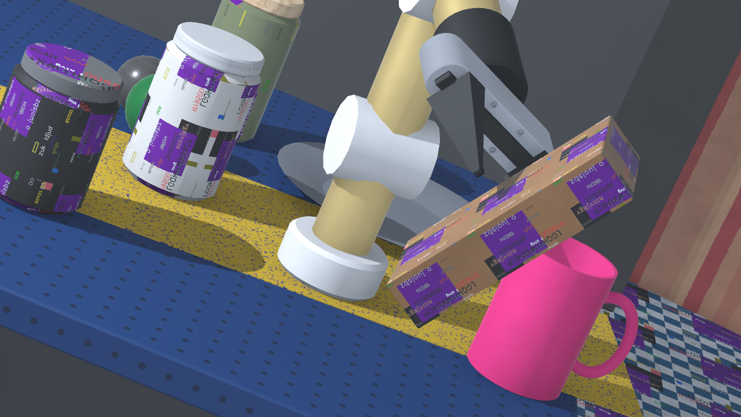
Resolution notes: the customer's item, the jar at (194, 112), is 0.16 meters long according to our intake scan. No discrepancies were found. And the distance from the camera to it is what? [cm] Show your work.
True span = 16.0 cm (given)
Endpoints: (161, 193), (226, 31)
Apparent span = √((226 − 161)² + (193 − 31)²) = 175 px
Focal length ≈ 2020 px
Distance from the camera = focal length × true span ÷ apparent span = 2020 × 16.0 ÷ 175 = 184.7 cm
